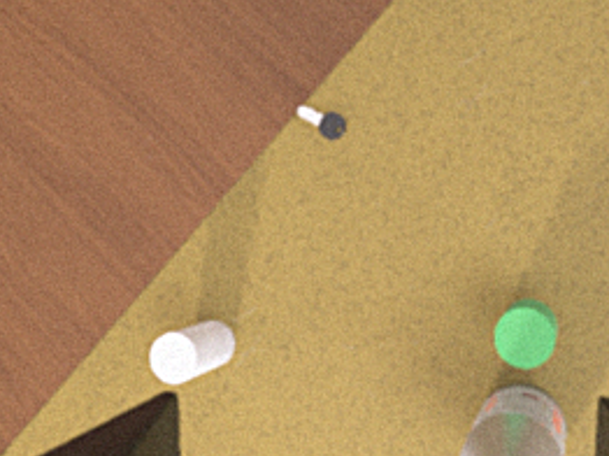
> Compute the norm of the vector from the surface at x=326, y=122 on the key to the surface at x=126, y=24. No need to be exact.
About 111 cm
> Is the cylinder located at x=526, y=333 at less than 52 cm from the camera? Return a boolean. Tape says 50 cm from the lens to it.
True
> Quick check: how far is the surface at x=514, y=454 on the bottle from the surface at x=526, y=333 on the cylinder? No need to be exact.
About 9 cm
